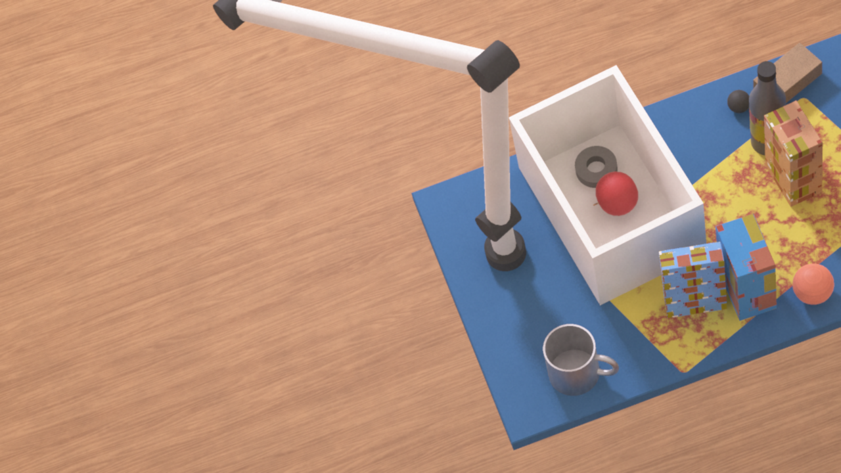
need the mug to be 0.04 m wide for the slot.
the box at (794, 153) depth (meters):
4.08
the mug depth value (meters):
4.14
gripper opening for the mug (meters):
0.11
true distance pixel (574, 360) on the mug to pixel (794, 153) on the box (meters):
0.49
